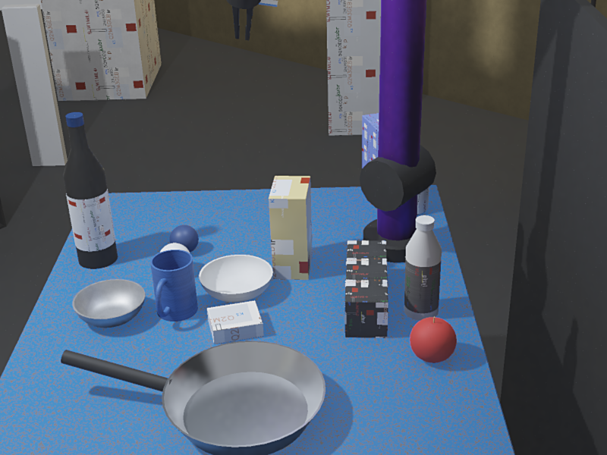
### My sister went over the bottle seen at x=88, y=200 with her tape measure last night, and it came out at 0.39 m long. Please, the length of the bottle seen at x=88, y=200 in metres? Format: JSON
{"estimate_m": 0.39}

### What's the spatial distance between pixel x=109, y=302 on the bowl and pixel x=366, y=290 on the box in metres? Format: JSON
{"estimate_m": 0.59}

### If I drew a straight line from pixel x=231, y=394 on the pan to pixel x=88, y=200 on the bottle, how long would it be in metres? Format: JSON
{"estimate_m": 0.64}

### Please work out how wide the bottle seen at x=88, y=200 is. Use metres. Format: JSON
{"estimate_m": 0.09}

